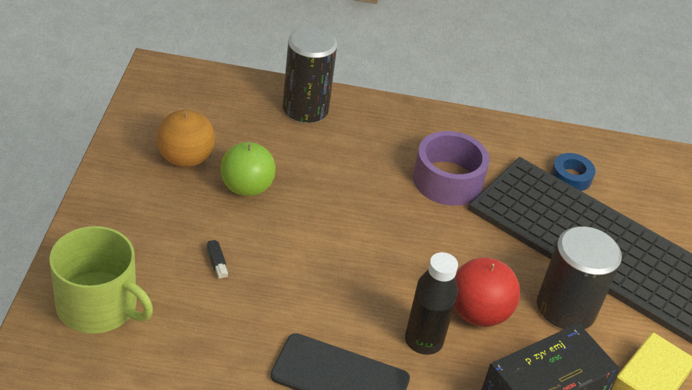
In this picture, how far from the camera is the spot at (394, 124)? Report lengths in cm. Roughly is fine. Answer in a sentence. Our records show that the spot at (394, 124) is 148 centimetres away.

The camera is 148 centimetres from the spot at (394, 124).

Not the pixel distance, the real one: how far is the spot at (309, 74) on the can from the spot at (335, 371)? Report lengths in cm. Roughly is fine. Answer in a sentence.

It comes to 43 centimetres.

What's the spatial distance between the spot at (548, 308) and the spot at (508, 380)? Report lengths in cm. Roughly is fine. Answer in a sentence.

I get 17 centimetres.

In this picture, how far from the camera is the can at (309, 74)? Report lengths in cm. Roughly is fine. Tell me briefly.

140 centimetres.

